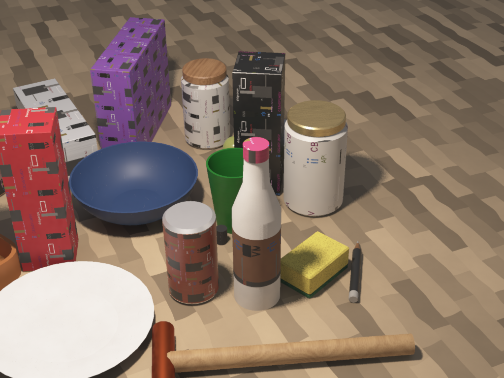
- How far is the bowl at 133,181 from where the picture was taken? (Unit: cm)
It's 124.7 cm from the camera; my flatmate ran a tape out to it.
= 124.7
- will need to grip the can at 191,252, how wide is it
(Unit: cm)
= 6.4
